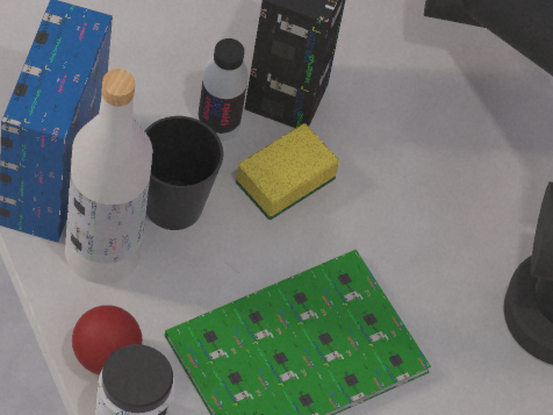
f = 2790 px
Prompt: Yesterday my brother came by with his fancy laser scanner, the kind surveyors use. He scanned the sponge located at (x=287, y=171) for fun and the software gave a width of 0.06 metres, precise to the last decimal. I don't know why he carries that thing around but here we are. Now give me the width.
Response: 0.06 metres

